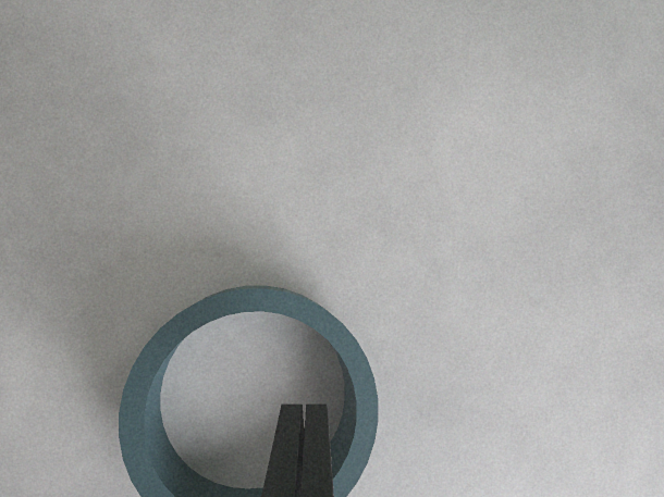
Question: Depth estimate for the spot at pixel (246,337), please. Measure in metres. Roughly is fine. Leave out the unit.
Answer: 0.18

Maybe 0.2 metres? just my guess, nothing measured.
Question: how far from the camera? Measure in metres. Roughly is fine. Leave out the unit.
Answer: 0.18

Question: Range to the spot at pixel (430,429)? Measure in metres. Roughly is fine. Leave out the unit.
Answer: 0.19

